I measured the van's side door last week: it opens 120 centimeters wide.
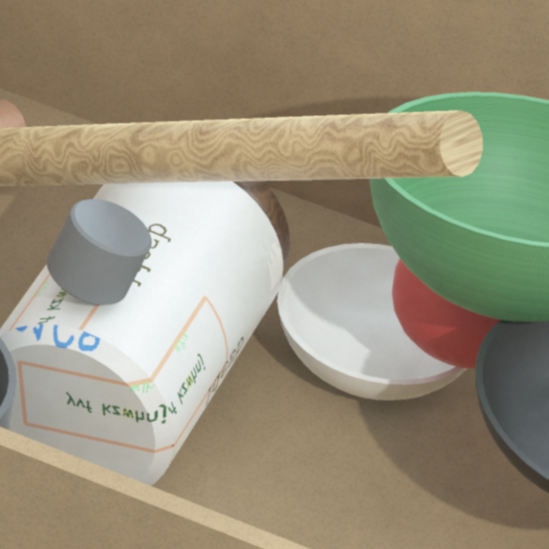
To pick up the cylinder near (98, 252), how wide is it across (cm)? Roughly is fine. 4 centimeters
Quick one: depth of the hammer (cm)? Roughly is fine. 151 centimeters
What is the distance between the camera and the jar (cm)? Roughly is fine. 150 centimeters
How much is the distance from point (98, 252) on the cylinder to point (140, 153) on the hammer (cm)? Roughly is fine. 6 centimeters
